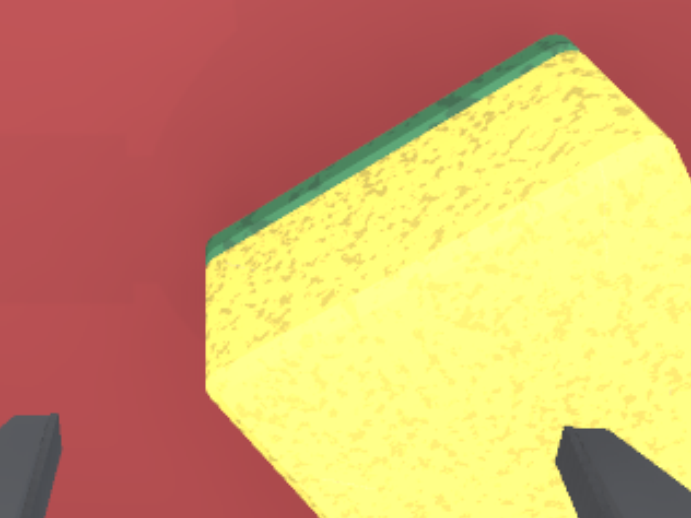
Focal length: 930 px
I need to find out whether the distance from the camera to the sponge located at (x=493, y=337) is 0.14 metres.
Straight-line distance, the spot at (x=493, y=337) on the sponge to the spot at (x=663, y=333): 0.022 metres.
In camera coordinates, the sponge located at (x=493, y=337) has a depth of 0.12 metres.
